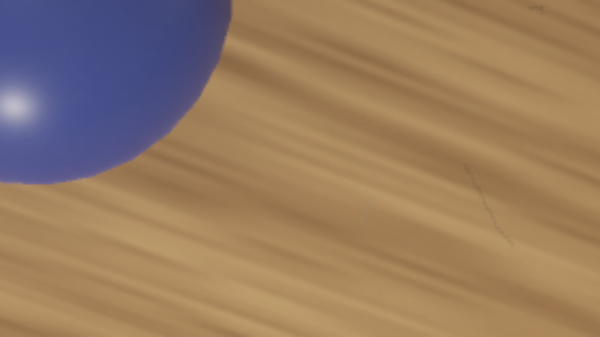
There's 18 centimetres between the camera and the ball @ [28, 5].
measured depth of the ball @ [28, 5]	18 centimetres
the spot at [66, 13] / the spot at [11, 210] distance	8.5 centimetres
